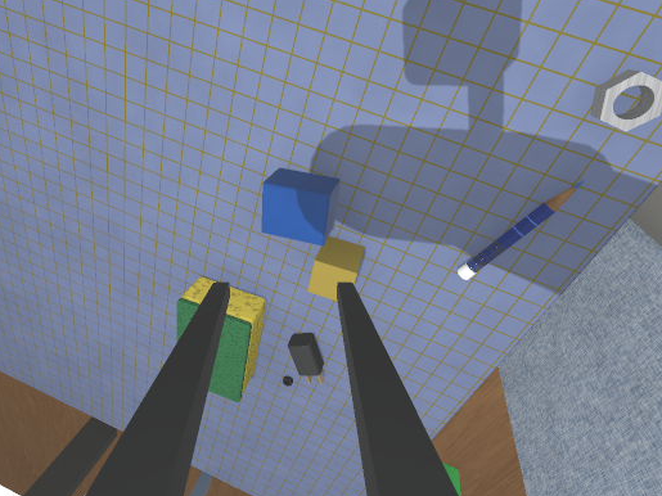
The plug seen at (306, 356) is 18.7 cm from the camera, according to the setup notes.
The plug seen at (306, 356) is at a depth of 18.7 cm.
